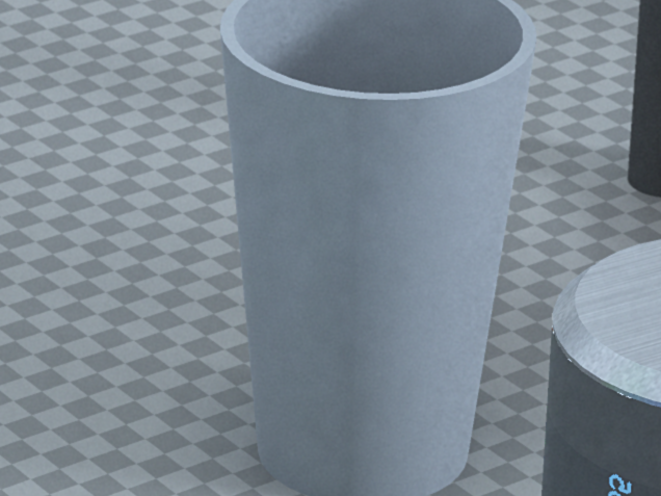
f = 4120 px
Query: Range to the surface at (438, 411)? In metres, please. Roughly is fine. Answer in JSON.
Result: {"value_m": 0.94}
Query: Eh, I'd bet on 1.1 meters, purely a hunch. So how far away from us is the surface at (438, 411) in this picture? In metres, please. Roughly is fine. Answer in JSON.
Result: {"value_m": 0.94}
